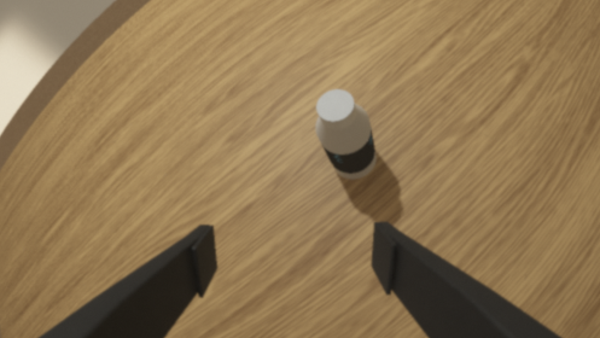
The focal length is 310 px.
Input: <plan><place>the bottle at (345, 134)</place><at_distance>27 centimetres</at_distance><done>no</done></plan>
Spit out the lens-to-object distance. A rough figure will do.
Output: approximately 25 centimetres
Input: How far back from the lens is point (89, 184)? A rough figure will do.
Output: approximately 45 centimetres
